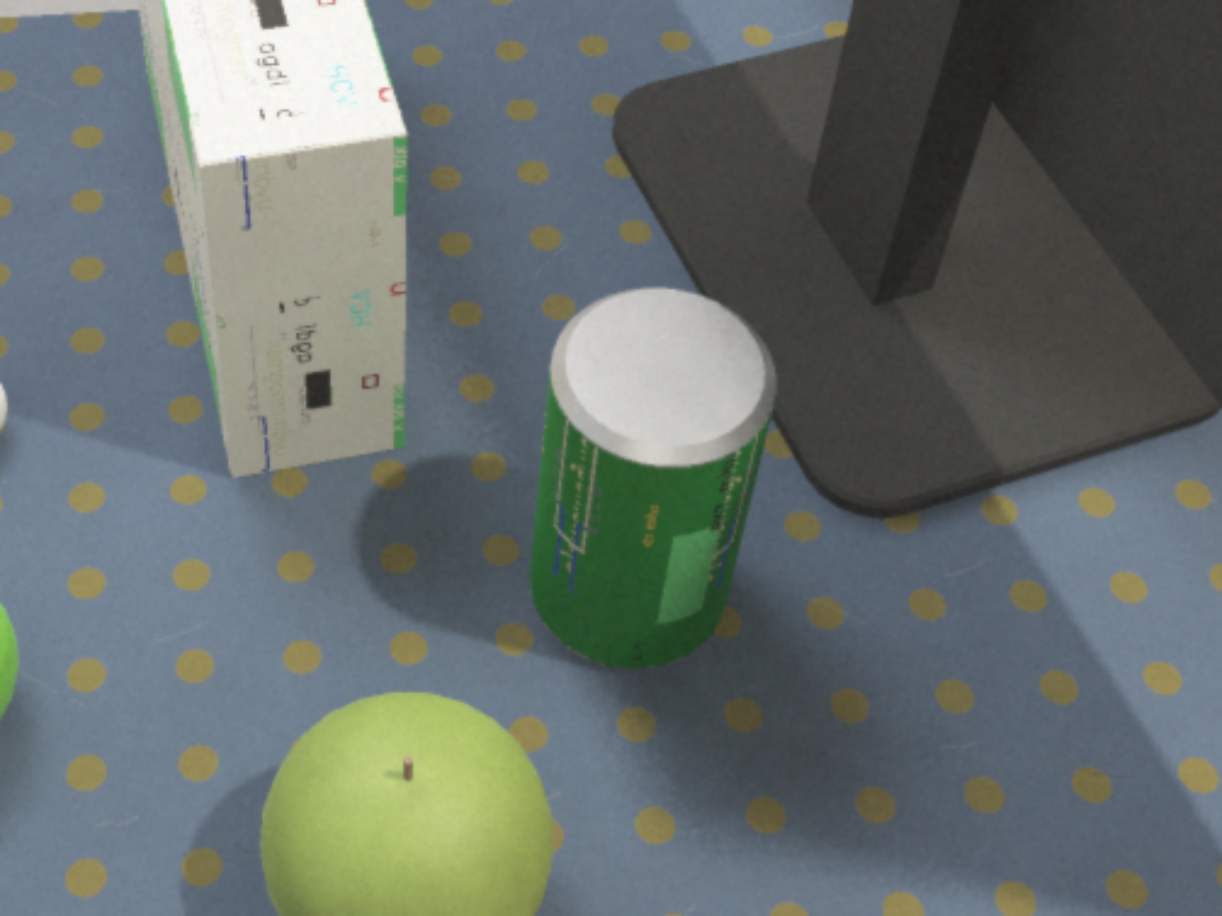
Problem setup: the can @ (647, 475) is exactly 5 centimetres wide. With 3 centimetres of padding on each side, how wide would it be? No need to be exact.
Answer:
11 centimetres.
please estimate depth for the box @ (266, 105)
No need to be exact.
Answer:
48 centimetres.
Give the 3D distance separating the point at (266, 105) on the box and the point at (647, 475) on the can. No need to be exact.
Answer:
12 centimetres.
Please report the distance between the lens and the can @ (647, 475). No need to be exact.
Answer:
46 centimetres.
